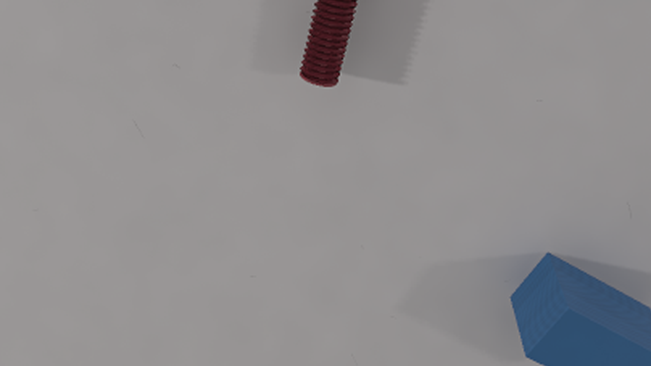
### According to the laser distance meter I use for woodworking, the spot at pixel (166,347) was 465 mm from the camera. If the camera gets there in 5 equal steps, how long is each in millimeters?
93

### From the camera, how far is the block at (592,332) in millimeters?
366

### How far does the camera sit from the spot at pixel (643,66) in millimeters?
355

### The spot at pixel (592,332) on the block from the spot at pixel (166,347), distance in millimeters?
269

